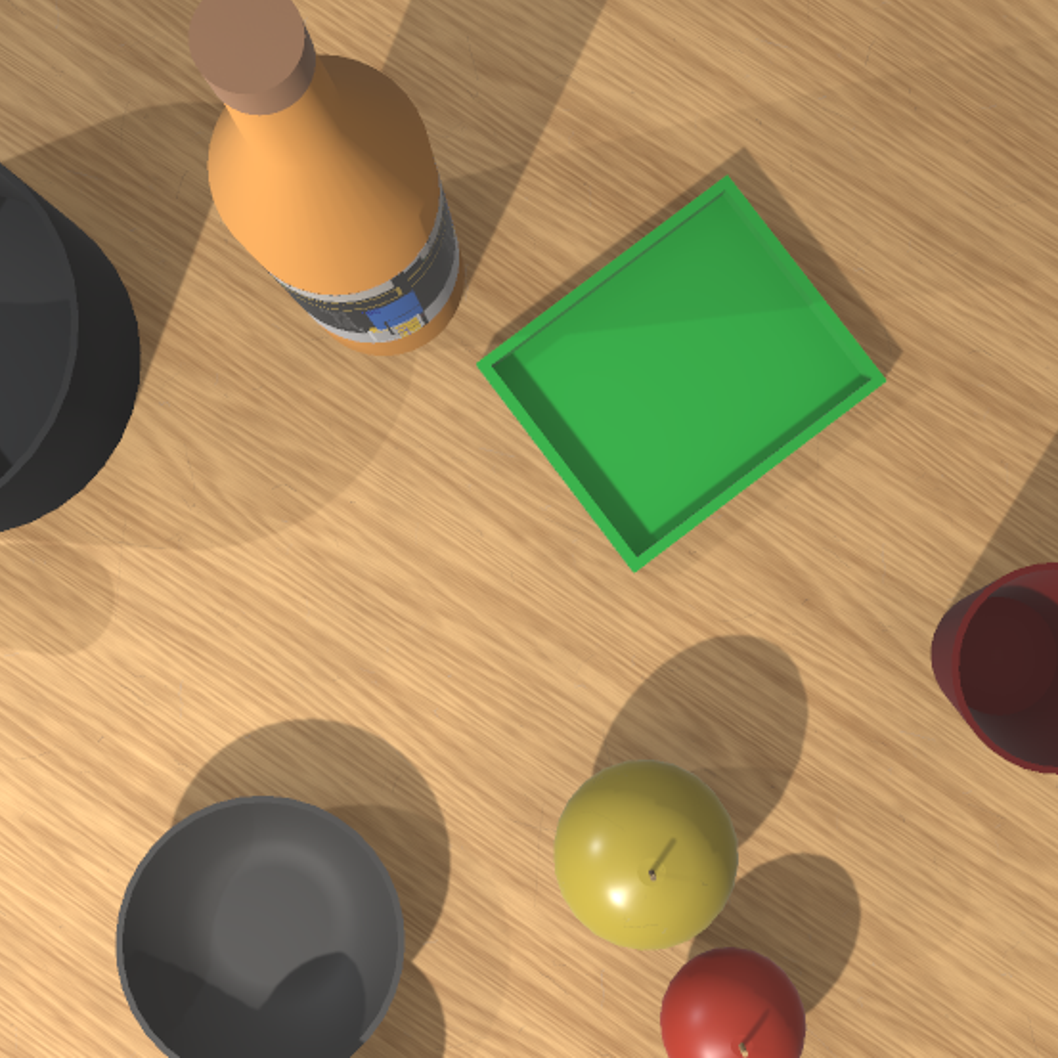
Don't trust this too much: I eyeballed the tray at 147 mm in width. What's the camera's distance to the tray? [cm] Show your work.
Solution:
Actual span: about 14.5 cm
Edge pixels: (555, 467), (805, 278)
Span in the image = sqrt((805 - 555)^2 + (467 - 278)^2) = 313 px
Focal length: about 1400 px
Depth = focal length * actual span / span in the image = 1400 * 14.5 / 313 = 64.9 cm
